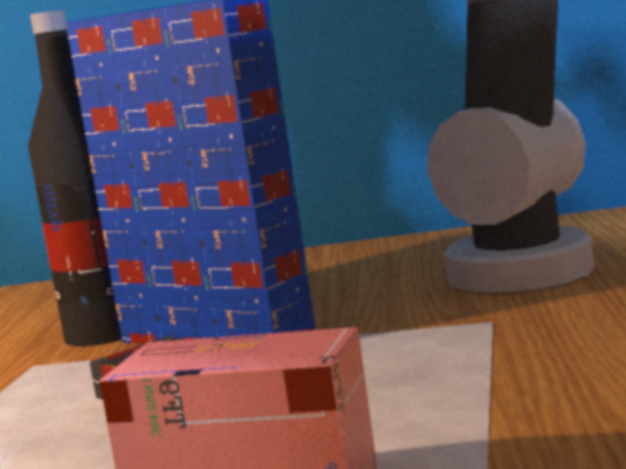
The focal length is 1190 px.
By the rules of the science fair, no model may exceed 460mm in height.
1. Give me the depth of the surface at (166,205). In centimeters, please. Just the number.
100.8
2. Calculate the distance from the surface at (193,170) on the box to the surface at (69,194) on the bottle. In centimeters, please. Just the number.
14.6
